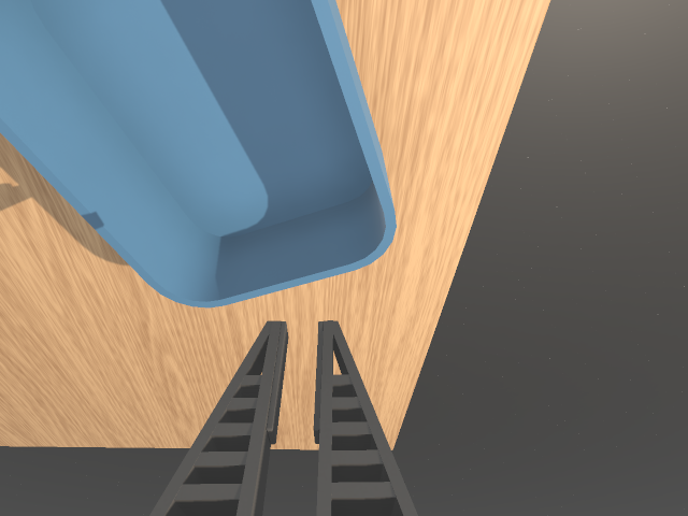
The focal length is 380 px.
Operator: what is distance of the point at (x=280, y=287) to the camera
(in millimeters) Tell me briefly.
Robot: I'd say 249 mm.
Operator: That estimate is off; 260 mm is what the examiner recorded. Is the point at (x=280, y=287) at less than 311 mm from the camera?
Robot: yes
